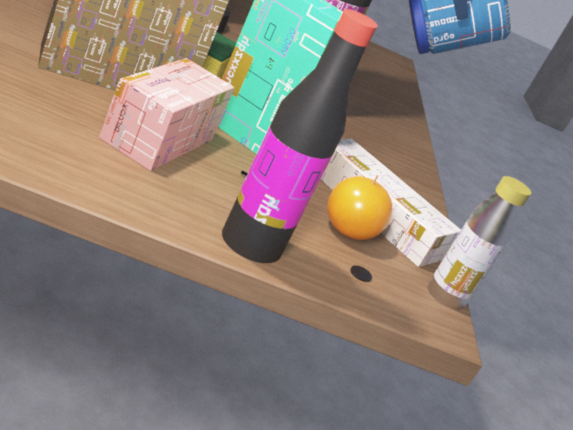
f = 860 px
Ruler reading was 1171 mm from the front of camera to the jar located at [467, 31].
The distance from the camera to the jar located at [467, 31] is 1171 mm.
